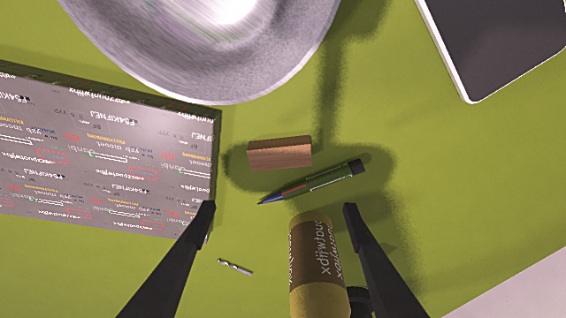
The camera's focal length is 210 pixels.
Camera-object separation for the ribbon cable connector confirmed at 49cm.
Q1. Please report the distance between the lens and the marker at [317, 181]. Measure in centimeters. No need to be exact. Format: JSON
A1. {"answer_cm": 22}

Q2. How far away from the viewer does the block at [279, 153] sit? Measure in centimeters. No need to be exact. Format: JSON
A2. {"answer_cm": 19}

